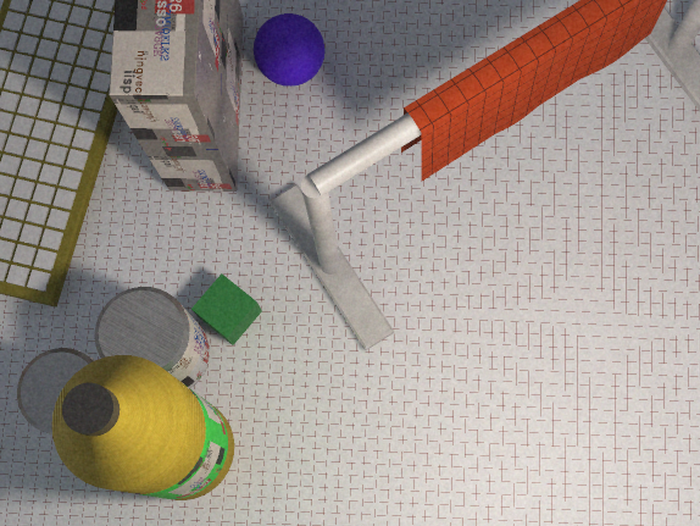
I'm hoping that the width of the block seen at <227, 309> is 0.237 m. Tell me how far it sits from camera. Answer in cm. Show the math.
Physical size: about 4.6 cm
Edges: (206, 292), (248, 326)
Apparent size = sqrt((248 - 206)^2 + (326 - 292)^2) = 54 px
Focal length: about 1100 px
Distance from the camera = focal length * physical size / apparent size = 1100 * 4.6 / 54 = 93.7 cm
